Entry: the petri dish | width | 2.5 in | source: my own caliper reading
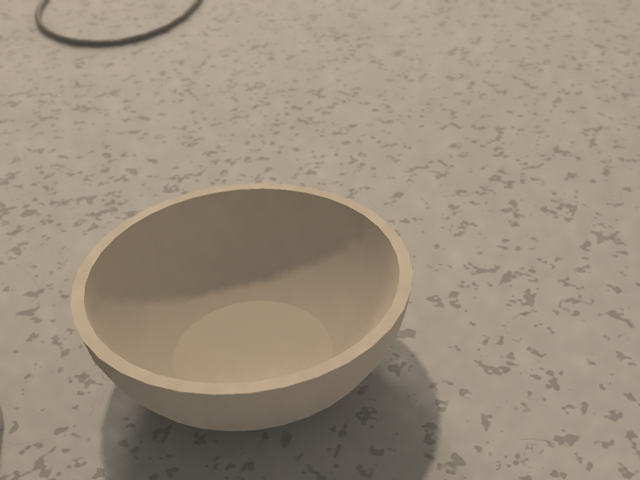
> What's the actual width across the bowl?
3 in
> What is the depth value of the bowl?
8.5 in
